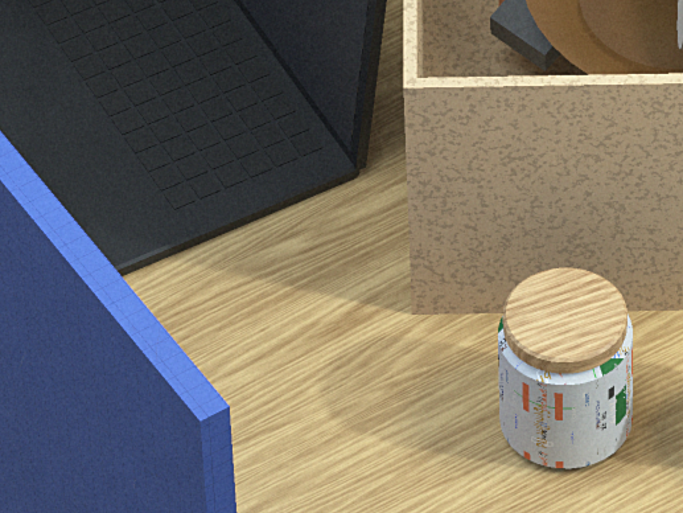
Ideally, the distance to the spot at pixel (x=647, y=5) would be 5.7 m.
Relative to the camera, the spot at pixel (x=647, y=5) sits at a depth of 4.62 m.
